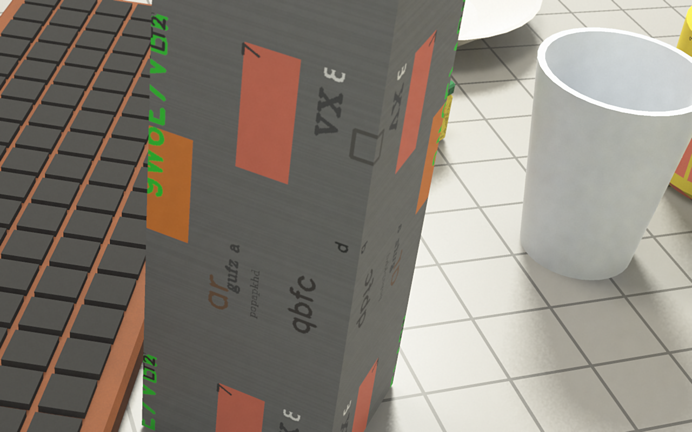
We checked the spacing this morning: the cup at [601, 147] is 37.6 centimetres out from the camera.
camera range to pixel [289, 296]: 28.8 centimetres
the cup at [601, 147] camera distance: 37.6 centimetres
